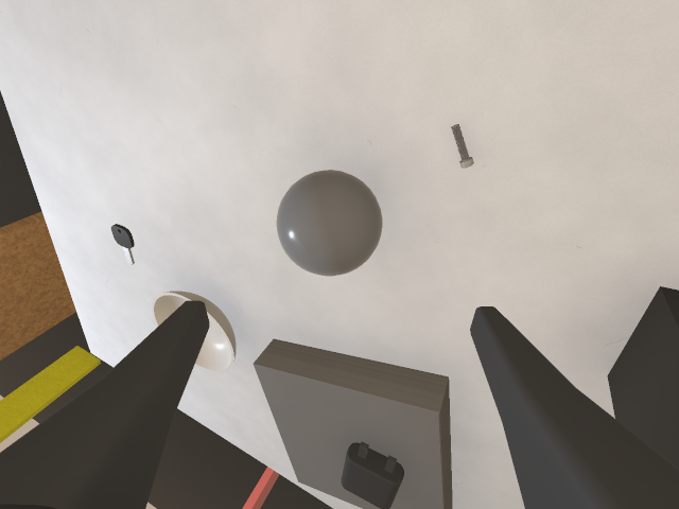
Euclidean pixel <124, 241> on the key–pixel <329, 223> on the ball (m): 0.26
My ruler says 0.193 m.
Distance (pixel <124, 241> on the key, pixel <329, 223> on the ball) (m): 0.193
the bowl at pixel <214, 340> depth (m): 0.268
